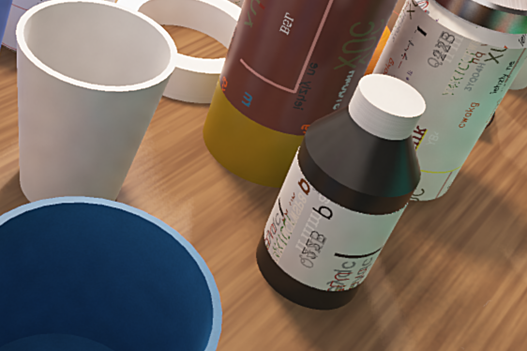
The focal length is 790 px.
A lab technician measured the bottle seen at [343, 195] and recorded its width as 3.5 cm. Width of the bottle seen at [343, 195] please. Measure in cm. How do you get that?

Real size = 3.5 cm, as given
There's nothing to calculate: the width is 3.5 cm.
